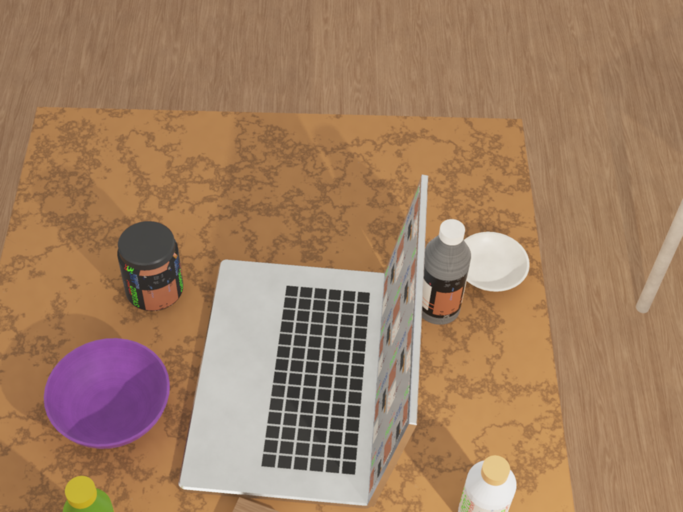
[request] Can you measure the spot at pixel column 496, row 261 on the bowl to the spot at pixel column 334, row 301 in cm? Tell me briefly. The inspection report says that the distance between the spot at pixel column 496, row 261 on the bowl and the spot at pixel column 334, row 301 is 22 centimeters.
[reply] The answer is 22 centimeters.
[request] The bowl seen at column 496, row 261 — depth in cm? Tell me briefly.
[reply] The depth is 140.1 centimeters.
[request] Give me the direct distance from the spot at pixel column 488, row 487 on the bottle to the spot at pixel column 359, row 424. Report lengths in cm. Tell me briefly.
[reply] Straight line: 19 centimeters.
